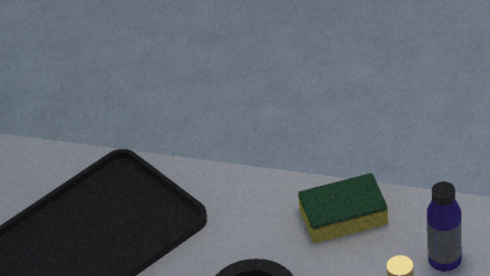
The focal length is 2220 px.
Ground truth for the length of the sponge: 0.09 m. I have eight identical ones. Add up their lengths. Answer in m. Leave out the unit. 0.72
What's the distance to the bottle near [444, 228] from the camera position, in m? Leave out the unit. 2.34
